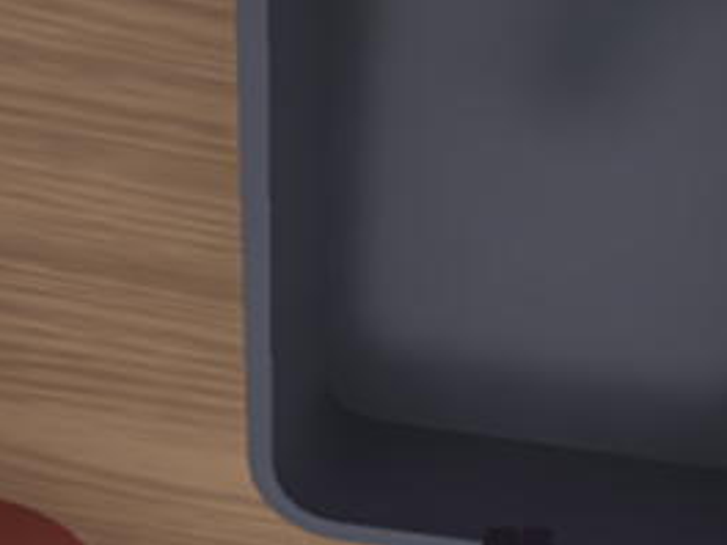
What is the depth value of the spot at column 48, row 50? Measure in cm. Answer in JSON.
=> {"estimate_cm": 28.2}
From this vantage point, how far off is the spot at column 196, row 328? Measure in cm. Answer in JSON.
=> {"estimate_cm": 31.9}
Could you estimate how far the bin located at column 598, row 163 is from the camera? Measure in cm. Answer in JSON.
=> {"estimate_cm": 24.4}
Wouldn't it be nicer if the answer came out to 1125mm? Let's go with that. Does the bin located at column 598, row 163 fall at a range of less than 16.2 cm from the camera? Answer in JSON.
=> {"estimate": false}
